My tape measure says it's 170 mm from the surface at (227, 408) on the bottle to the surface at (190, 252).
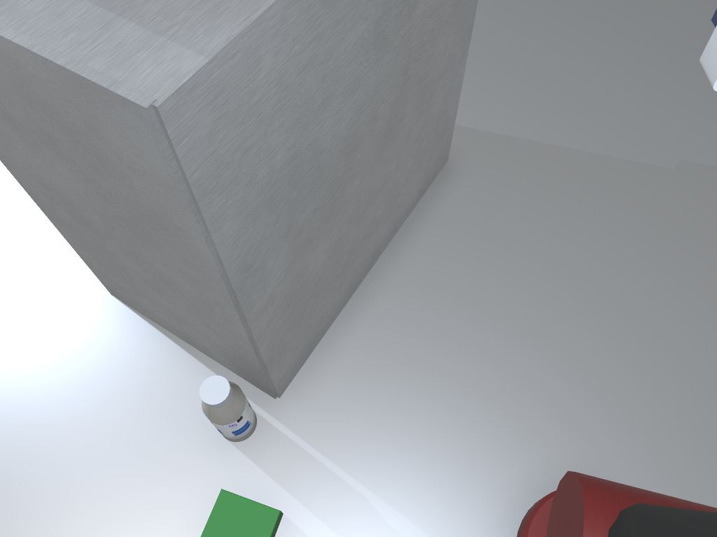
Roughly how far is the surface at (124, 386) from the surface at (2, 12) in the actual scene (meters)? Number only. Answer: 0.373
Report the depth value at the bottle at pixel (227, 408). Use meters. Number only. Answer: 0.448
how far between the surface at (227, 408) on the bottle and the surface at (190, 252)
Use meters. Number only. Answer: 0.17
